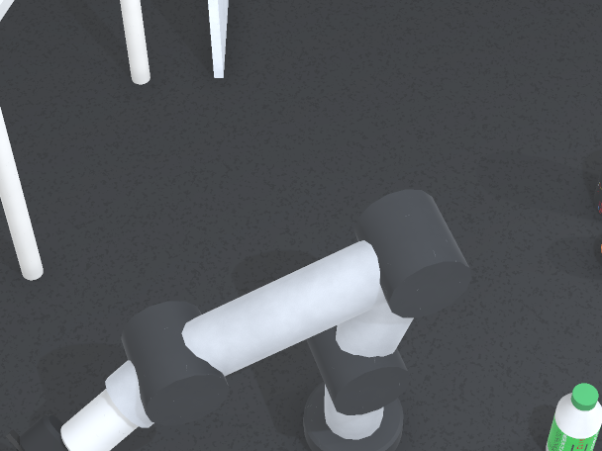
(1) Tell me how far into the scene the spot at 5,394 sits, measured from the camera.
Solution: 175 centimetres.
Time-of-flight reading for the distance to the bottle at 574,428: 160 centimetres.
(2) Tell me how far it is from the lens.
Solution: 160 centimetres.
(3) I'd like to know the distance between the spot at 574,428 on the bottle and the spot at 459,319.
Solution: 27 centimetres.
